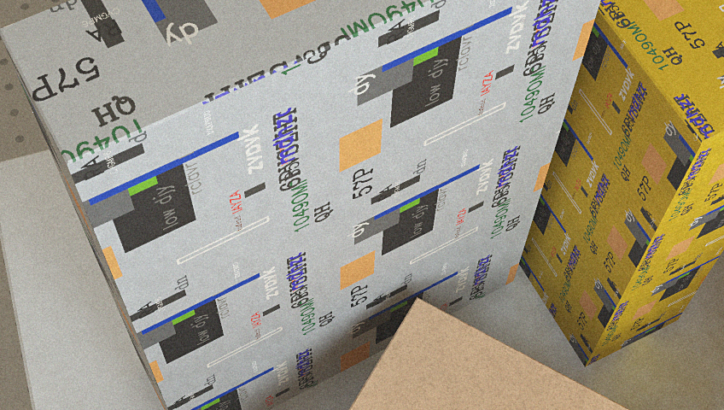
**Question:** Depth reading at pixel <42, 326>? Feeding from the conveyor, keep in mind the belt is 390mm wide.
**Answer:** About 629mm.

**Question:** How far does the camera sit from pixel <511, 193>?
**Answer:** About 537mm.

